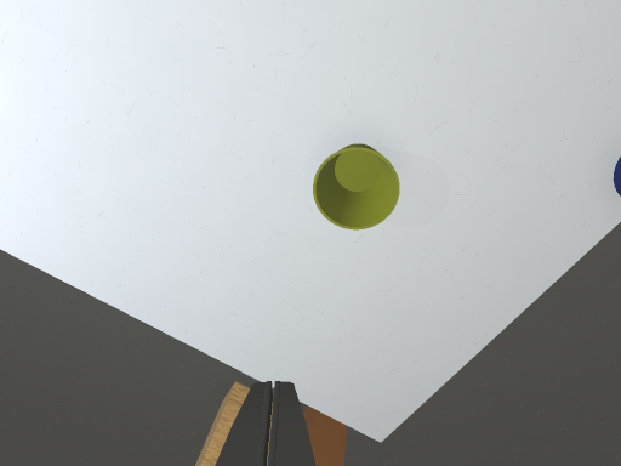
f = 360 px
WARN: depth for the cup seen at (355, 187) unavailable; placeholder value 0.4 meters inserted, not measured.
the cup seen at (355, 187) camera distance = 0.44 meters
